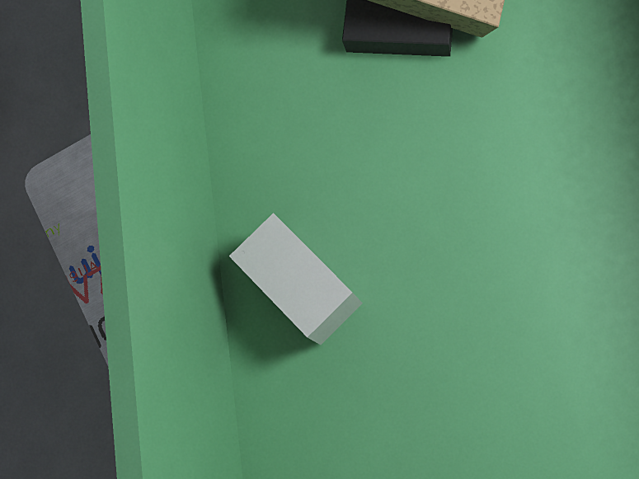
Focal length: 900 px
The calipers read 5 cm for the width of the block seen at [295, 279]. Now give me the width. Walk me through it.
Real size ≈ 5.0 cm (given)
No estimate is needed, so the answer is 5.0 cm.
